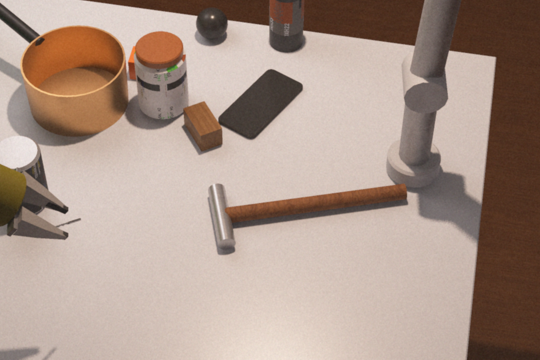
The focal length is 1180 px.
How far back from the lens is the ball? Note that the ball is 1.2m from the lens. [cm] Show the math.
Depth = 120.0 cm (your figure)
There's nothing to calculate: the depth is 120.0 cm.
